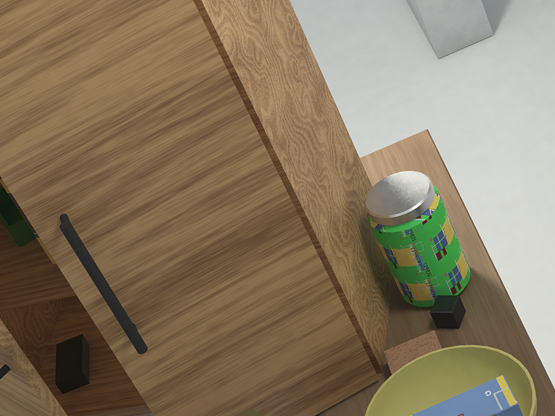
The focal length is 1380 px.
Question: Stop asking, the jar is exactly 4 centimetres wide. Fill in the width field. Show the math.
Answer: Physical span = 4.0 cm (from the question)
No estimate is needed, so the answer is 4.0 cm.
